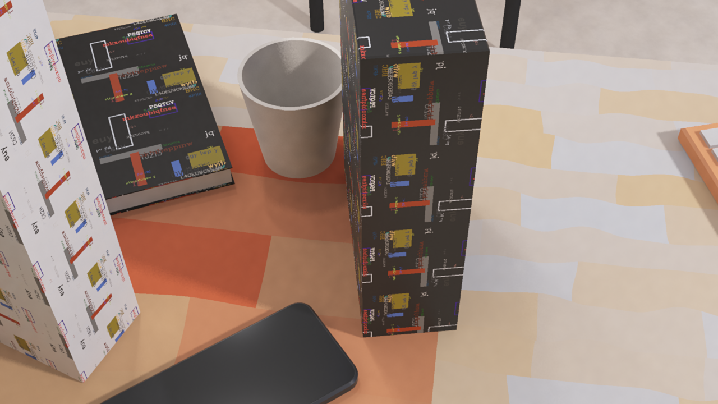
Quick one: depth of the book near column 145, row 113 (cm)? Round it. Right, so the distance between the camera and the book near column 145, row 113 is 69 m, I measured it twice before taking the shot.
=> That 69 m doesn't fit this picture. I'd estimate 69 cm.
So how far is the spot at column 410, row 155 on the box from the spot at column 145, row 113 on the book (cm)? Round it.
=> around 30 cm
